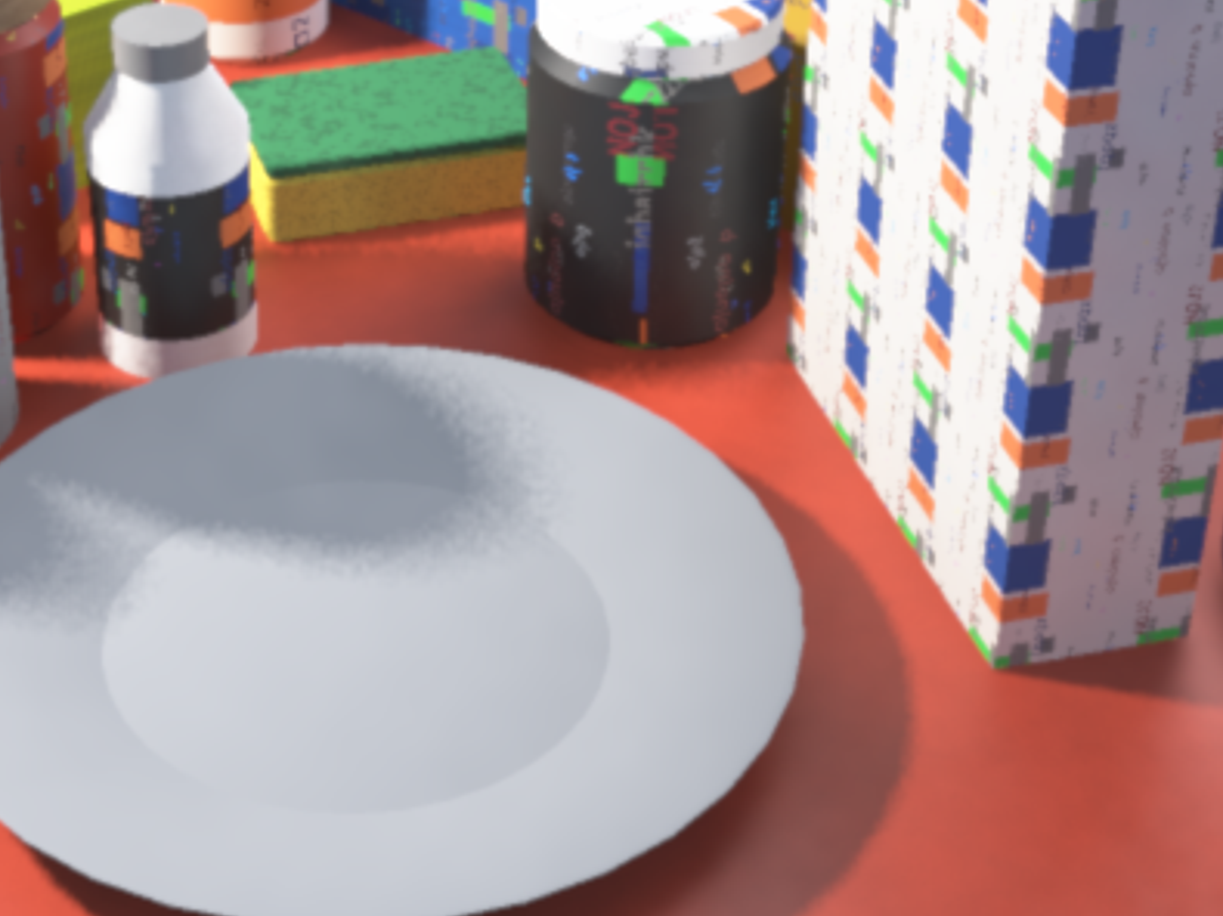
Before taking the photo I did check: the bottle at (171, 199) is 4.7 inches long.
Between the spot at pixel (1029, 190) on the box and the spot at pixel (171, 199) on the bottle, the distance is 10.9 inches.
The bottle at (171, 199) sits 31.4 inches from the camera.
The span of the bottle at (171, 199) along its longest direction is 4.7 inches.
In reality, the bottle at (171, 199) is 2 inches wide.
